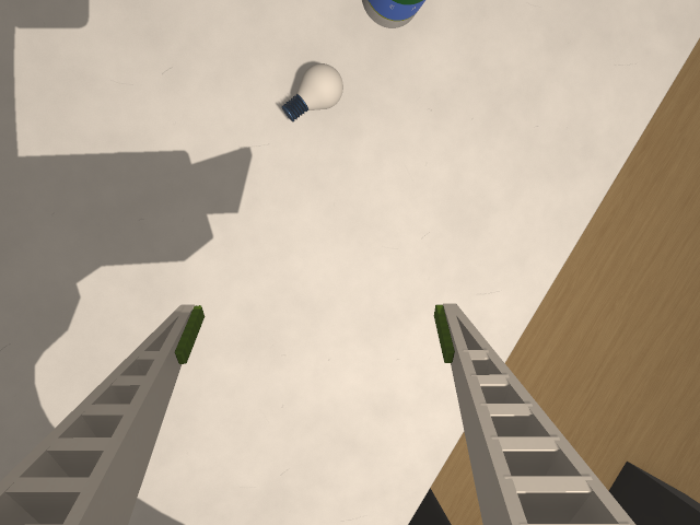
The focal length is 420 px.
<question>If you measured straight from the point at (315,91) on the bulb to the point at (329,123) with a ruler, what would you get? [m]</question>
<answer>0.041 m.</answer>
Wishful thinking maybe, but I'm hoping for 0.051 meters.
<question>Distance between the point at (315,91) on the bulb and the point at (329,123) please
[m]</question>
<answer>0.041 m.</answer>
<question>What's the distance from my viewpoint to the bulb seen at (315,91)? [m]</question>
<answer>0.348 m.</answer>
